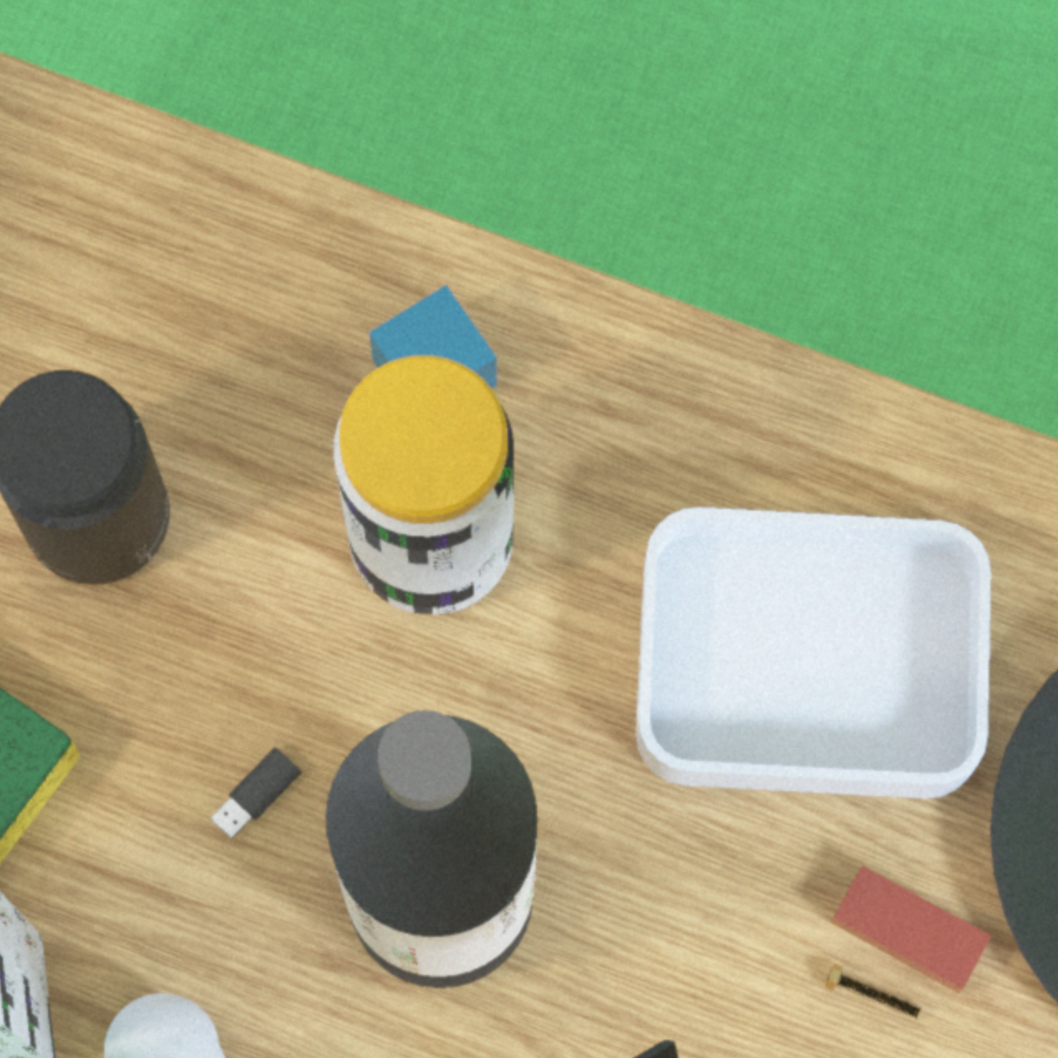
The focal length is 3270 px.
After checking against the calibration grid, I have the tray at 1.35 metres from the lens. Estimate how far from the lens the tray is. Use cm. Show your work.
Depth = 135.0 cm (given)
Answer: 135.0 cm
